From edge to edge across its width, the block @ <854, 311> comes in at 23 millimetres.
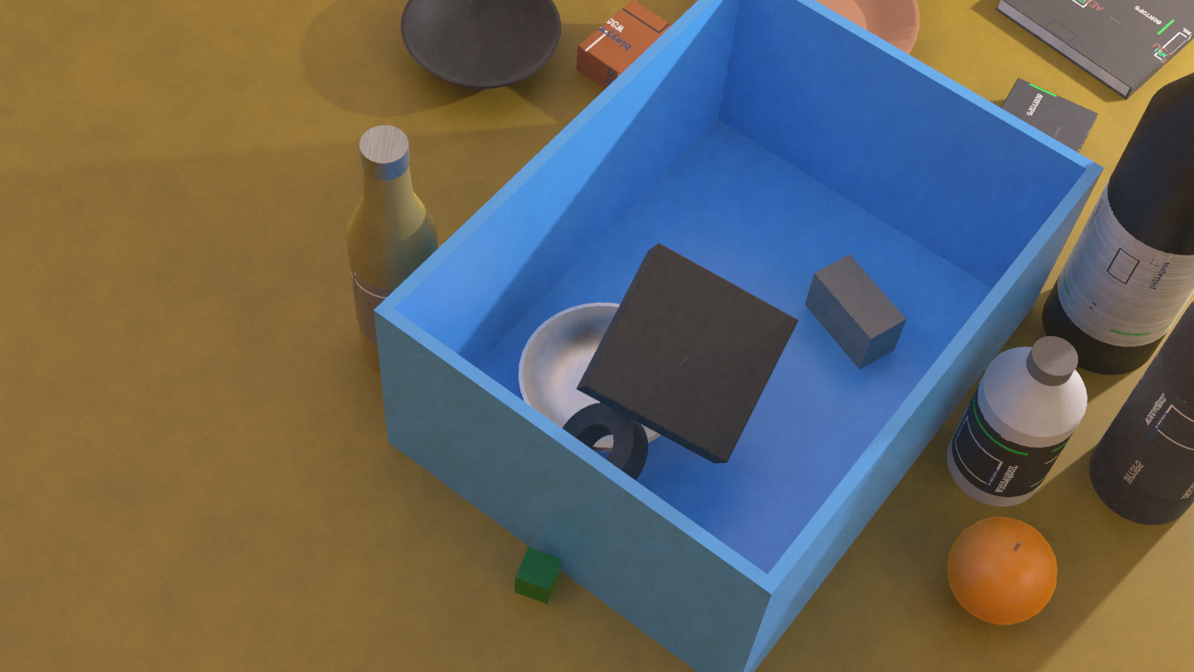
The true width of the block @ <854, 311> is 23 millimetres.
